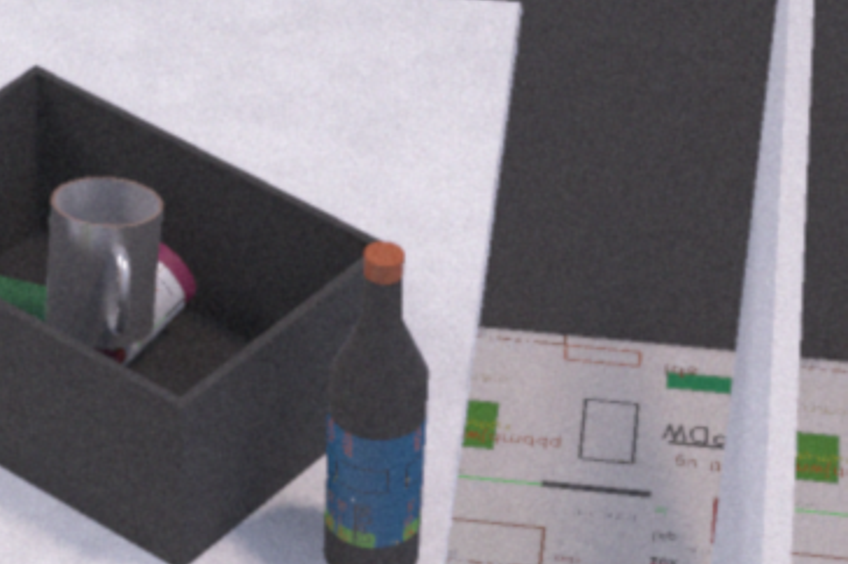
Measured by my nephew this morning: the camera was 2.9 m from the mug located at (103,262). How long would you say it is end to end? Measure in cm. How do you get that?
Depth: about 290.0 cm (given)
Edges: (97, 346), (108, 179)
Span in pixels = sqrt((108 - 97)^2 + (346 - 179)^2) = 167 px
Focal length: about 3990 px
Physical span = depth * span in pixels / focal length = 290.0 * 167 / 3990 = 12.1 cm
